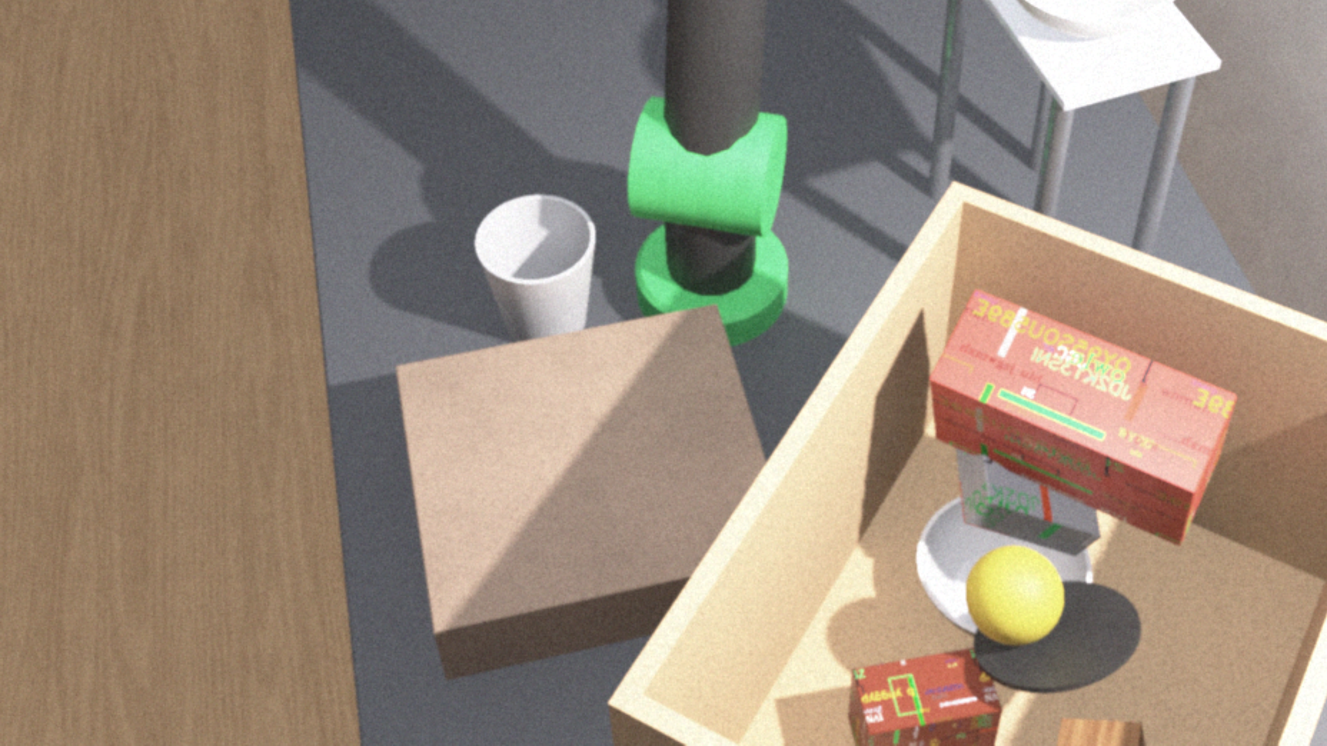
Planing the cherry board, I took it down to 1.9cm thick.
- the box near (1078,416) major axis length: 16.4cm.
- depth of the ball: 99.6cm.
